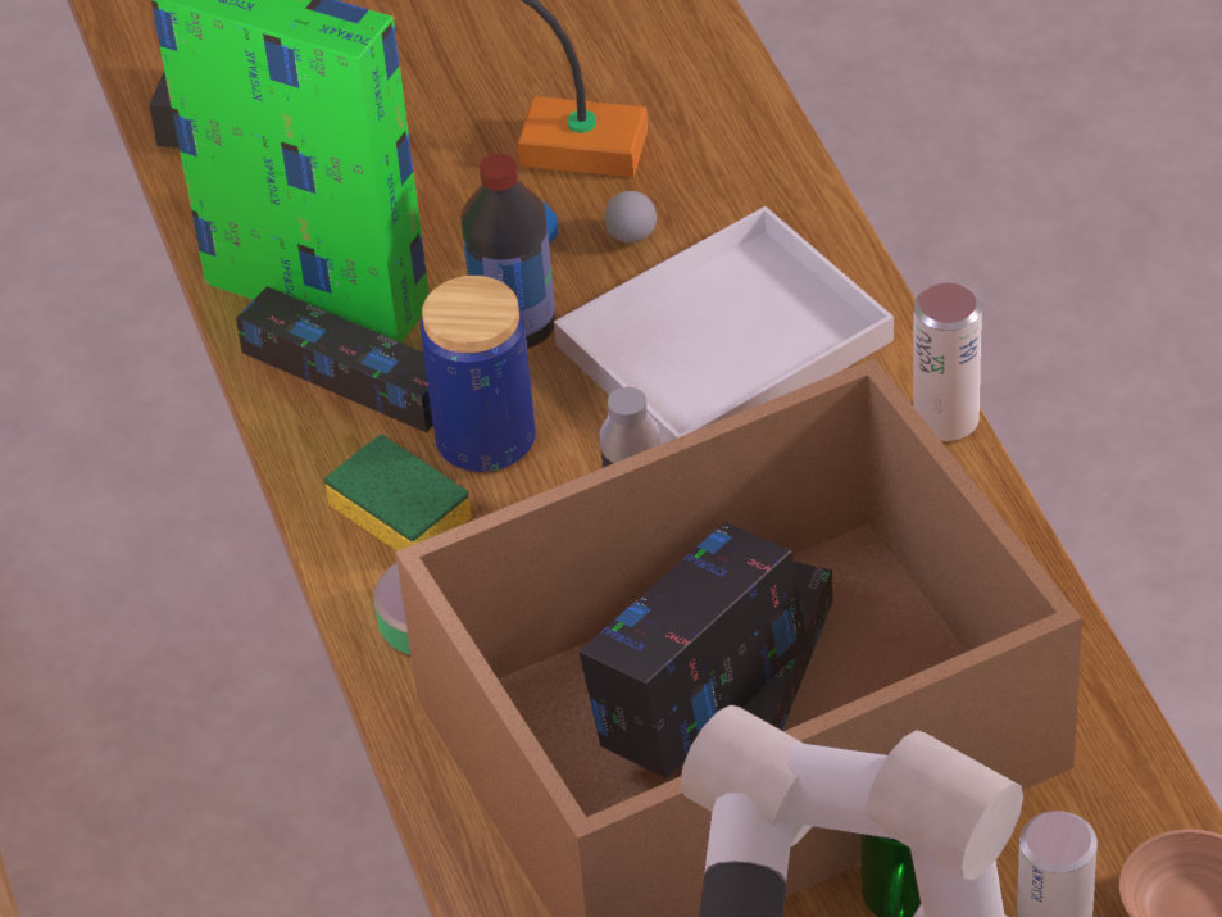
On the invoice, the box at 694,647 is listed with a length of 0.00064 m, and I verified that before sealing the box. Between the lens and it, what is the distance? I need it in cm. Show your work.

0.00064 m can't be right, so I'll go by the picture.
Real span ≈ 19.3 cm
Opposite edges: (599, 736), (791, 557)
Span in pixels = √((791 - 599)² + (736 - 557)²) = 262 px
Focal length ≈ 3670 px
Distance = focal length · real span / span in pixels = 3670 · 19.3 / 262 = 270.3 cm
